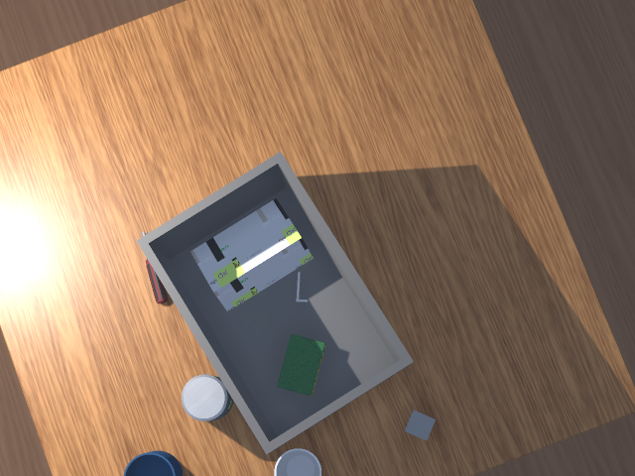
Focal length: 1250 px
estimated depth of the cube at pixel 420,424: 2.05m
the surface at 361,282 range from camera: 1.9m
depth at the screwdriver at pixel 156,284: 2.11m
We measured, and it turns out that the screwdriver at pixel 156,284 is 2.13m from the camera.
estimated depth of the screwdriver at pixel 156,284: 2.13m
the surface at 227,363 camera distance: 2.02m
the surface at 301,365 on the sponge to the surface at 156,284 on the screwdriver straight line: 0.28m
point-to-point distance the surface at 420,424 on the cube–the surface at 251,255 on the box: 0.39m
